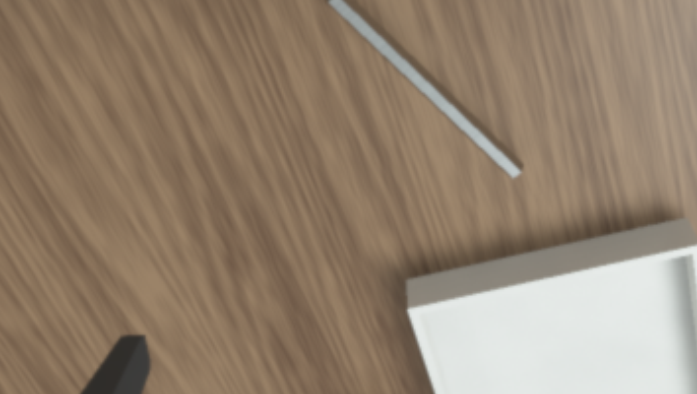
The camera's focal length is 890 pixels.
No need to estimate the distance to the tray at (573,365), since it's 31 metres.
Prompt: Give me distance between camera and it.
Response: That 31 metres doesn't fit this picture. I'd estimate 0.283 metres.

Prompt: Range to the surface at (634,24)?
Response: 0.22 metres

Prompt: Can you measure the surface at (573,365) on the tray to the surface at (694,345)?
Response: 0.038 metres

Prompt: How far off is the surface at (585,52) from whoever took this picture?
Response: 0.225 metres

